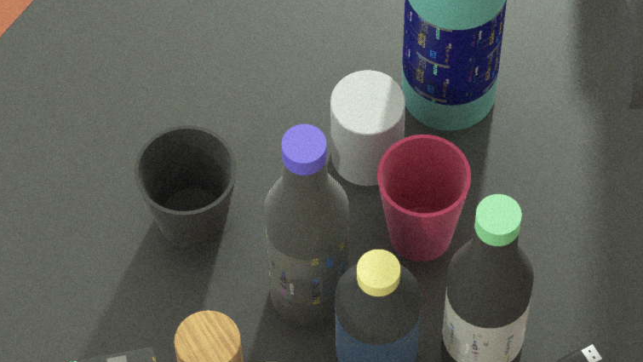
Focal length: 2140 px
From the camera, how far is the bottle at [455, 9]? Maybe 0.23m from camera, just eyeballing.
Roughly 1.54m.

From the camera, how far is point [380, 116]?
Roughly 1.61m.

